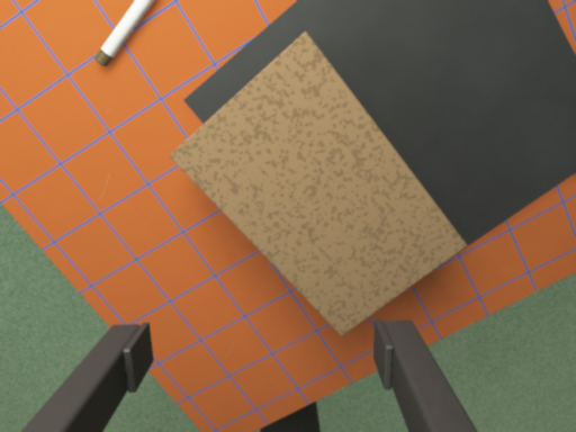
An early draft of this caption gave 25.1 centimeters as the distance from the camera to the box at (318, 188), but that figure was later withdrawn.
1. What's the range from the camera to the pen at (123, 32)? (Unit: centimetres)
30.6 cm
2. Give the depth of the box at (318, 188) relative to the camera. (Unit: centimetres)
27.4 cm
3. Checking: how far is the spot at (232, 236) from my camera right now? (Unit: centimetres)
37.4 cm
